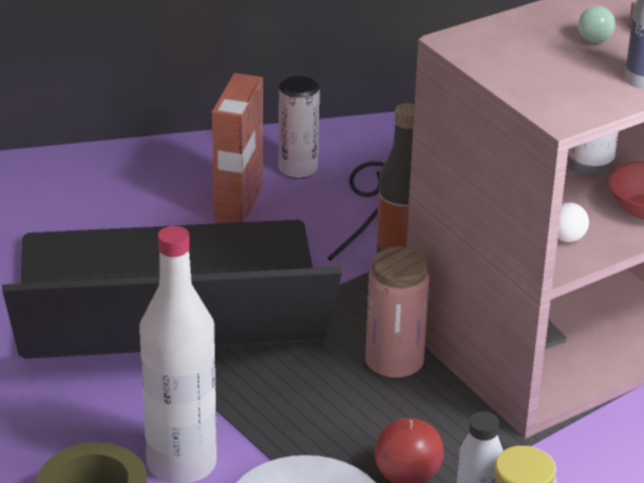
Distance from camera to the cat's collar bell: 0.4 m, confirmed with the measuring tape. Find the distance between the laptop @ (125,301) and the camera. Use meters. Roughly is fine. 2 m
